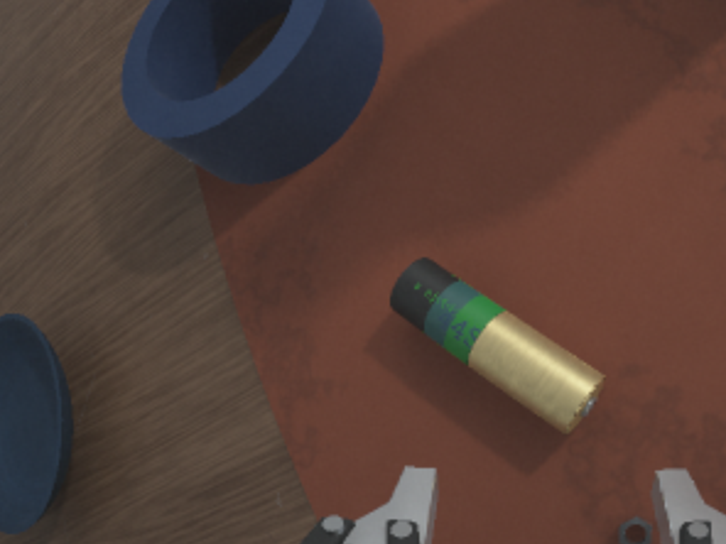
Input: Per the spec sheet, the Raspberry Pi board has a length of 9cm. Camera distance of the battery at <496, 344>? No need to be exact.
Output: 18cm.
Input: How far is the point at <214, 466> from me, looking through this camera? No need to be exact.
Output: 24cm.
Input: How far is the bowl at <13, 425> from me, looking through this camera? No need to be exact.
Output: 31cm.
